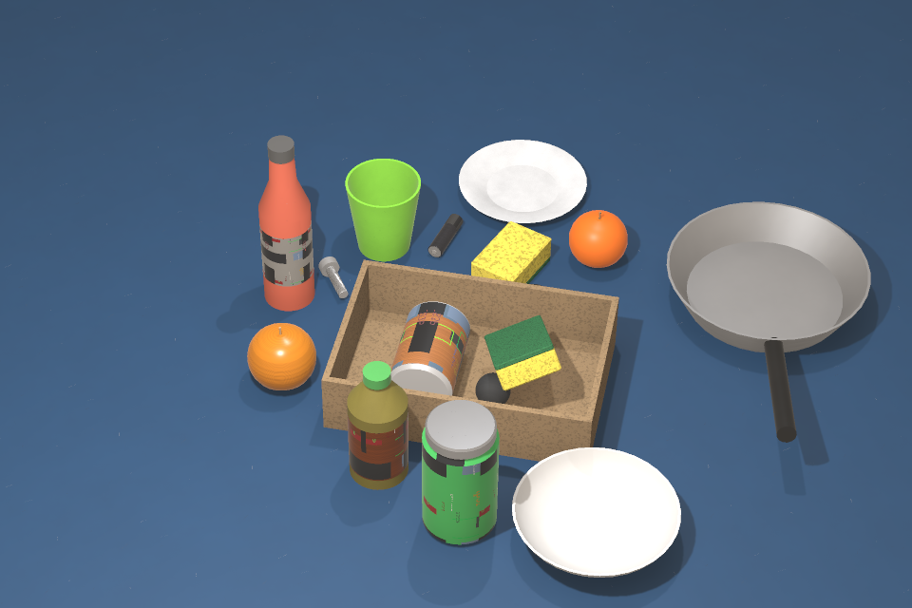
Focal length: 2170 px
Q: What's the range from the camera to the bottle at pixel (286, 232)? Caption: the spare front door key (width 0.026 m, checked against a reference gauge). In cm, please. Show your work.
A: Physical span ≈ 5.9 cm
Edge pixels: (259, 225), (310, 221)
Apparent span = sqrt((310 - 259)^2 + (225 - 221)^2) = 51 px
Depth = focal length * physical span / apparent span = 2170 * 5.9 / 51 = 251.0 cm
